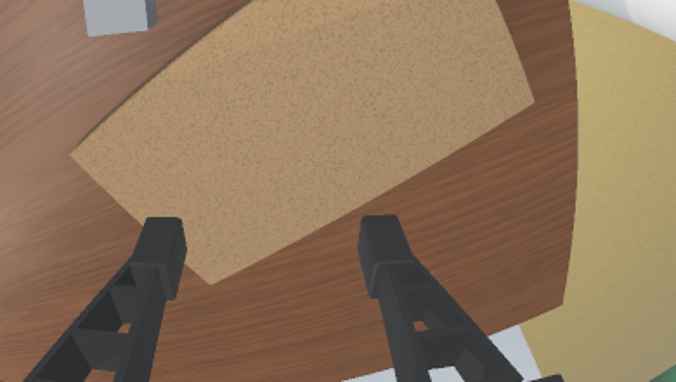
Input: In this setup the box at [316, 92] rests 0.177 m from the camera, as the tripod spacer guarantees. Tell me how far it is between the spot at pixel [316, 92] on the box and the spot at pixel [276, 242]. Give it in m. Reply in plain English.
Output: Going straight from the spot at pixel [316, 92] on the box to the spot at pixel [276, 242] covers 0.089 m.
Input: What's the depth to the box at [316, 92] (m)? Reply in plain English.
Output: The camera sees the box at [316, 92] at a depth of 0.177 m.
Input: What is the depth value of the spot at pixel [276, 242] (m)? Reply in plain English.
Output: The camera depth at the spot at pixel [276, 242] is 0.223 m.
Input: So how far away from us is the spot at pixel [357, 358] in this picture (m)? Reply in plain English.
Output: The range from the camera to the spot at pixel [357, 358] is 0.349 m.
